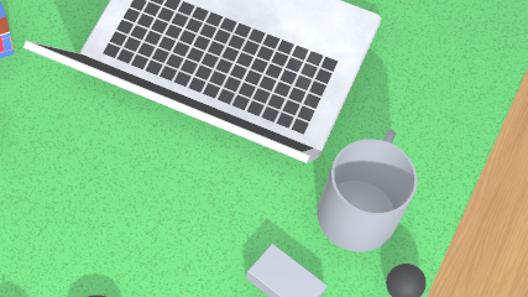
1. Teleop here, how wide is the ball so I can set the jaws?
I'd say 41mm.
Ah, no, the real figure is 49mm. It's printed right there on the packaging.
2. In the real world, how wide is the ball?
49mm
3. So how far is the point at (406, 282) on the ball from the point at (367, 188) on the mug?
It comes to 166mm.
